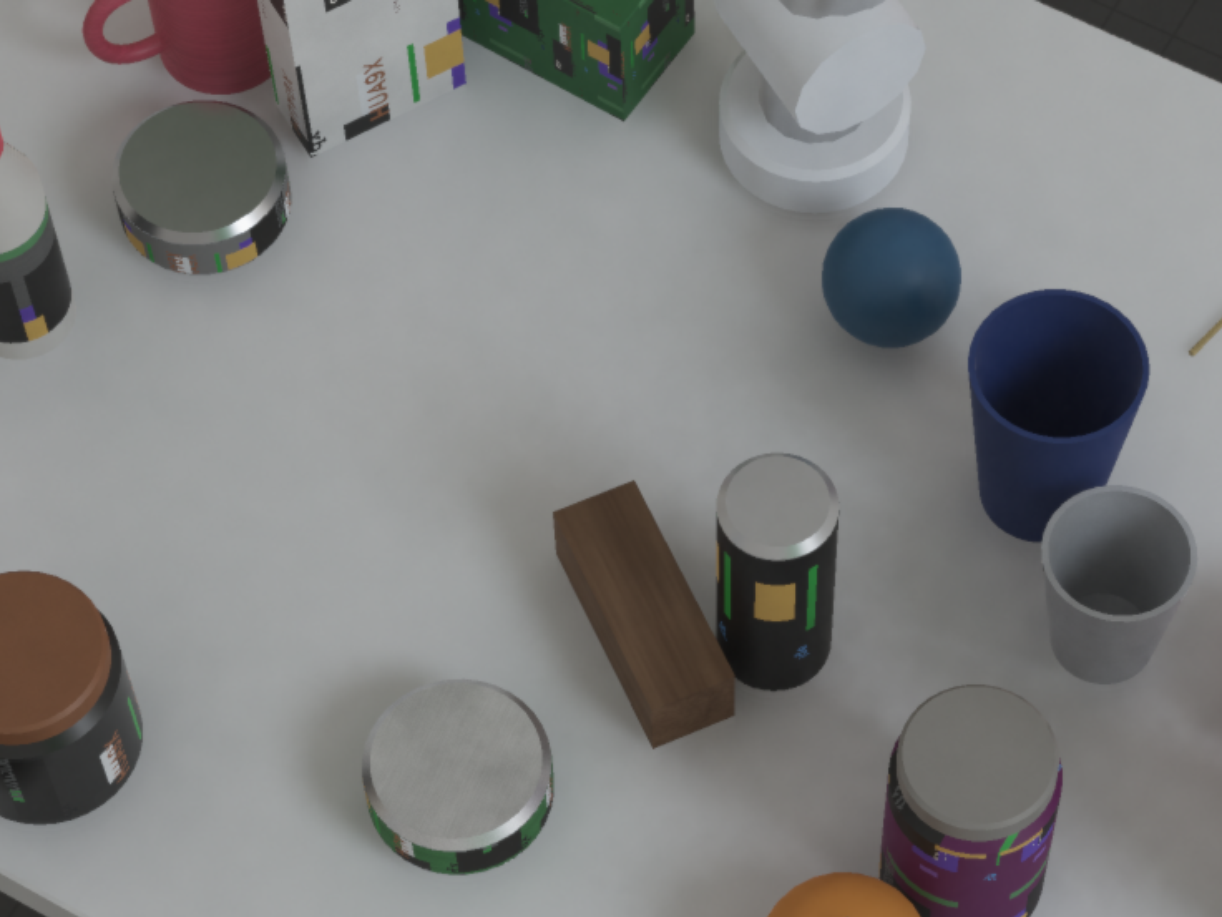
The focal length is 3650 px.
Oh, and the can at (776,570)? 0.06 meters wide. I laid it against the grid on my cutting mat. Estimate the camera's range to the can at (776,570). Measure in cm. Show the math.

Physical span ~ 6.0 cm (given)
Edges: (716, 571), (834, 571)
Span in pixels = 834 - 716 = 118 px
Depth = focal length * physical span / span in pixels = 3650 * 6.0 / 118 = 185.6 cm
